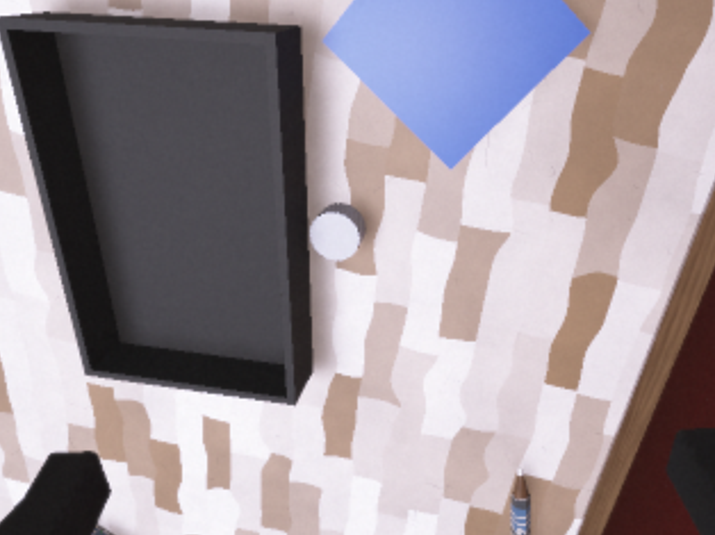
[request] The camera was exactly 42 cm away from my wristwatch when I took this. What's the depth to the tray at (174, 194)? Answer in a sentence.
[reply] Measured from the camera, the tray at (174, 194) is 32.1 cm away.
